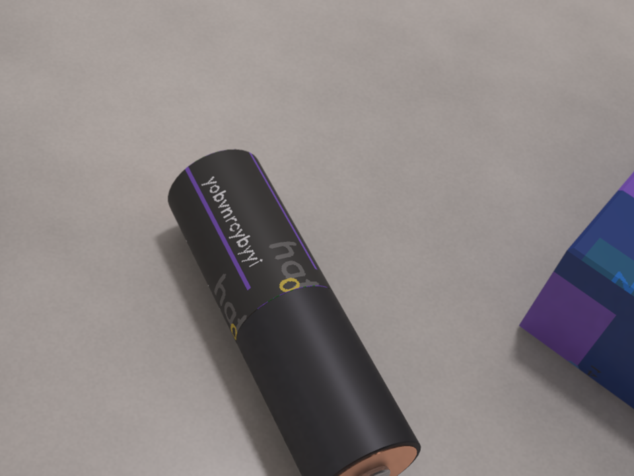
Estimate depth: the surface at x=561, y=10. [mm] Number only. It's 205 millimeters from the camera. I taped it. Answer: 205
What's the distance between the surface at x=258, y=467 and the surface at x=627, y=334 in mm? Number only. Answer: 54
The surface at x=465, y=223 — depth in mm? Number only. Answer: 165
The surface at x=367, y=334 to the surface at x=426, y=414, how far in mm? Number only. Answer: 15
